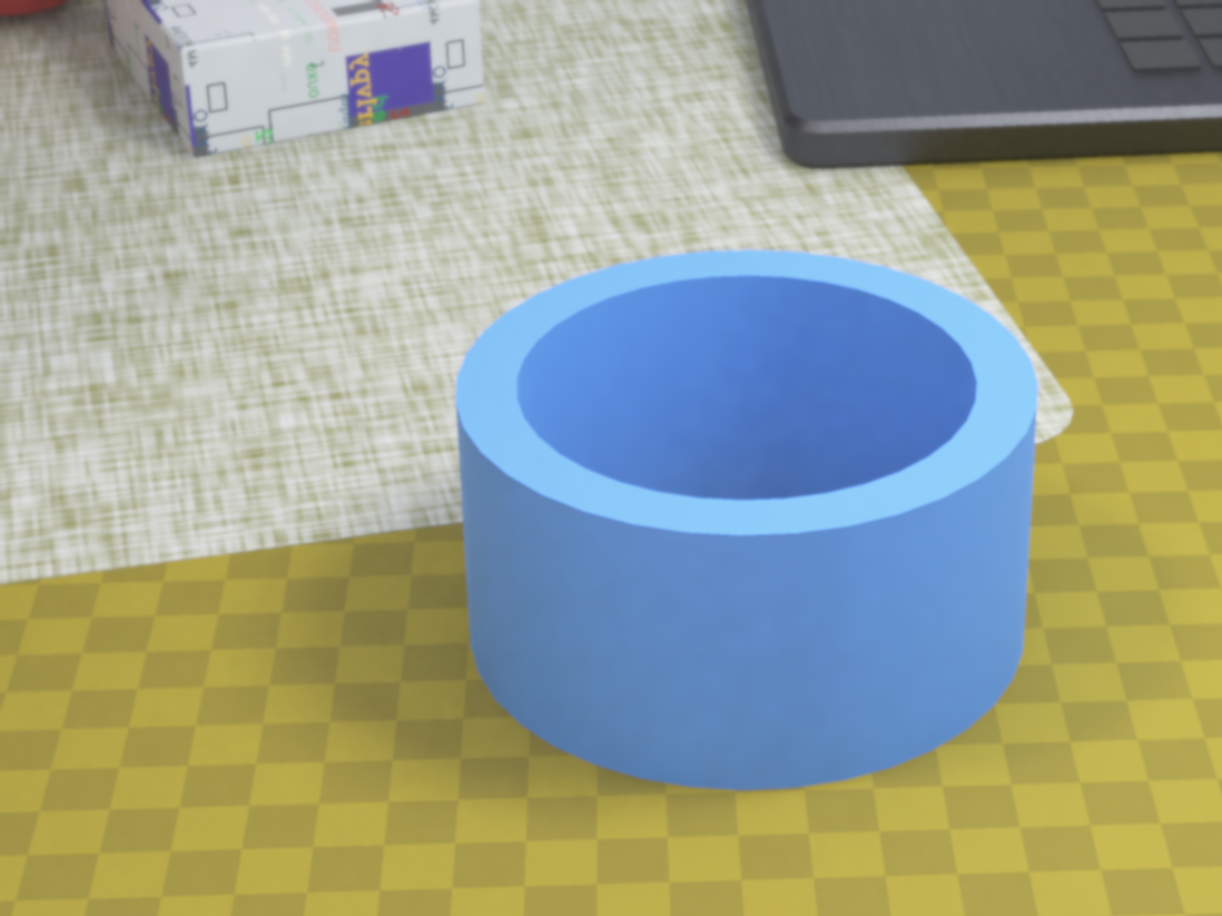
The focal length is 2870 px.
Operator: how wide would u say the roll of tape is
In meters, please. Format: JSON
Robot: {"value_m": 0.092}
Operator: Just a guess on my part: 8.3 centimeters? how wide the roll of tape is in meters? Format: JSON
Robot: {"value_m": 0.092}
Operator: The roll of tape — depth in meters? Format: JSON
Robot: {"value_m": 0.438}
